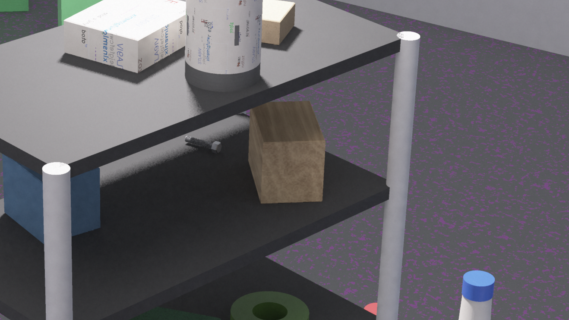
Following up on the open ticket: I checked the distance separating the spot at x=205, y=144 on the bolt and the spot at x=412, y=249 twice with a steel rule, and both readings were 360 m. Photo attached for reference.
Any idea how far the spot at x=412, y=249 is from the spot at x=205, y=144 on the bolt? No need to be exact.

That 360 m doesn't fit this picture. I'd estimate 2.2 m.

